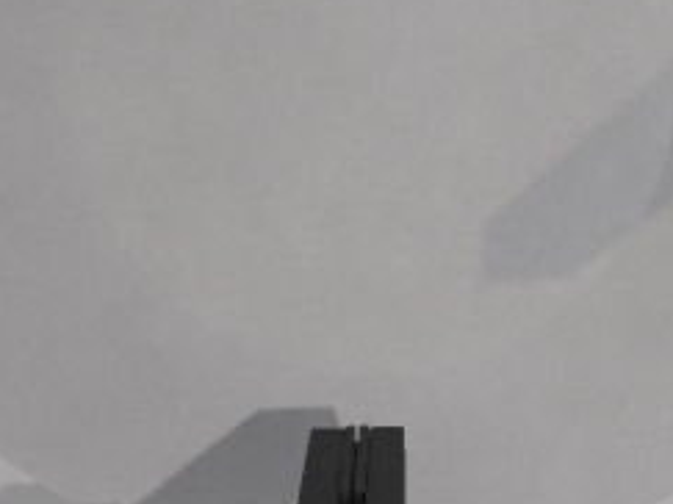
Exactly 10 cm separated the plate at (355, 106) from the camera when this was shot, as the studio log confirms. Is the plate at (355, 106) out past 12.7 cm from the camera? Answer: No.
